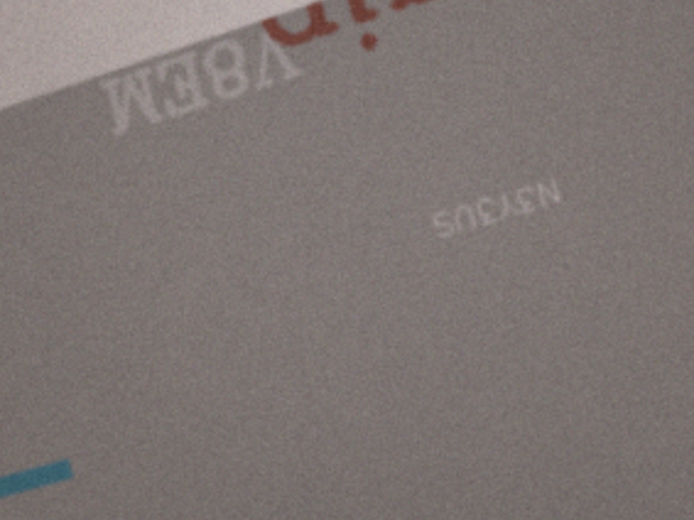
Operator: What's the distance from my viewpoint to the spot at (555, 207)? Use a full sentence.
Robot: Seen from the camera, the spot at (555, 207) lies at a depth of 5.3 in.
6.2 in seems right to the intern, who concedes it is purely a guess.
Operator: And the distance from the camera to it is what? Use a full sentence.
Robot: The depth of the spot at (555, 207) is 5.3 in.
